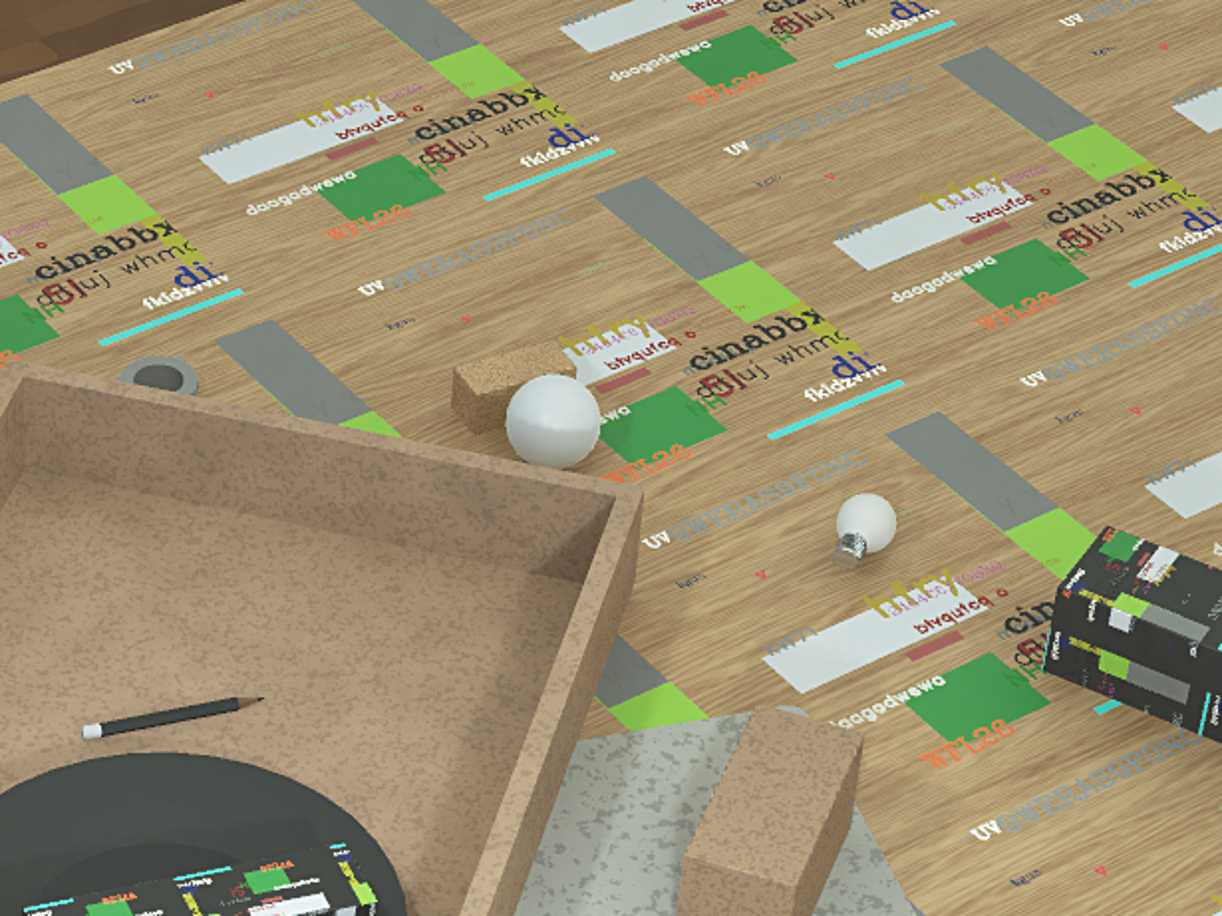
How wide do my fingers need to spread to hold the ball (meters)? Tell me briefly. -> My estimate is 0.06 m.
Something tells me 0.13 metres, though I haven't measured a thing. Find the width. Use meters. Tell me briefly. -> I'd estimate 0.06 m.
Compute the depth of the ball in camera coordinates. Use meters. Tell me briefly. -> Close to 2.69 m.
